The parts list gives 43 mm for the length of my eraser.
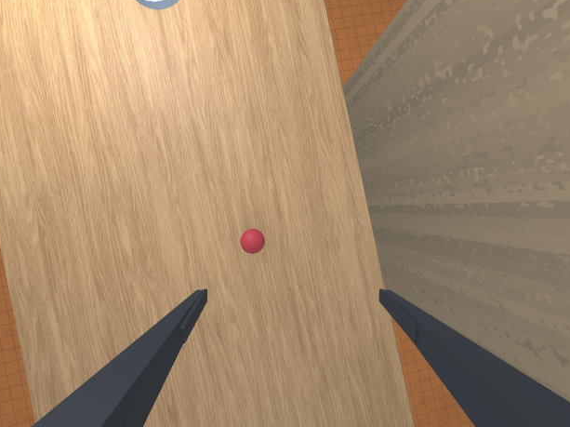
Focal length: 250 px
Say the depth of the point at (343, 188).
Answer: 445 mm
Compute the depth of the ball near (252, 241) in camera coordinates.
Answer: 386 mm
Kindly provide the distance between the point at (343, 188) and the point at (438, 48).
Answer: 448 mm
